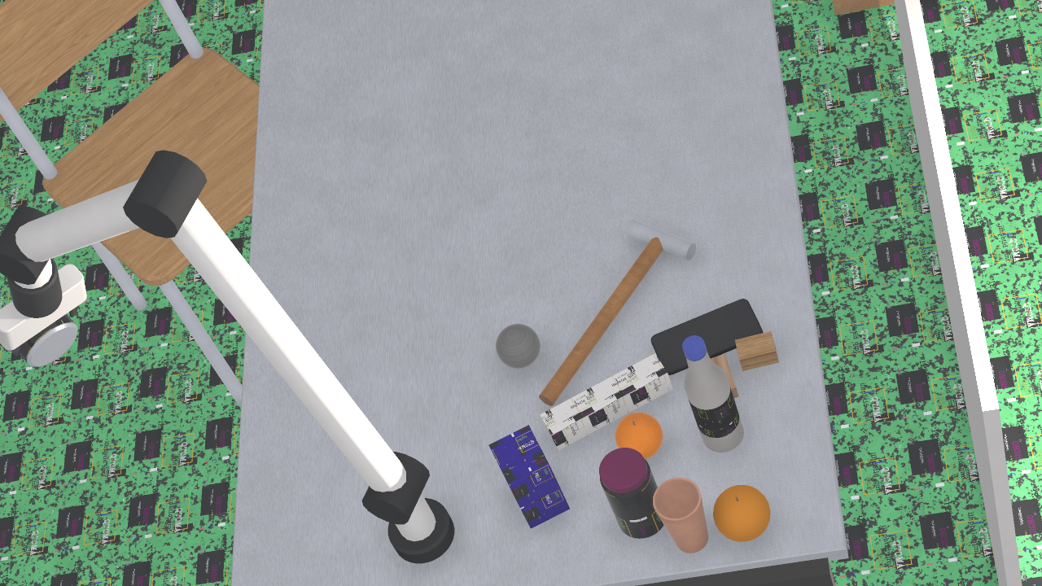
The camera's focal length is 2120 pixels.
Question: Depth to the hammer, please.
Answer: 3.15 m

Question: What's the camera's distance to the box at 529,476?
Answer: 2.89 m

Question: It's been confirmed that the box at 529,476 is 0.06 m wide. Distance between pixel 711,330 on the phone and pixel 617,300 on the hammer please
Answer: 0.15 m

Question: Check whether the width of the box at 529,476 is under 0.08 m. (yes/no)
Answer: Yes

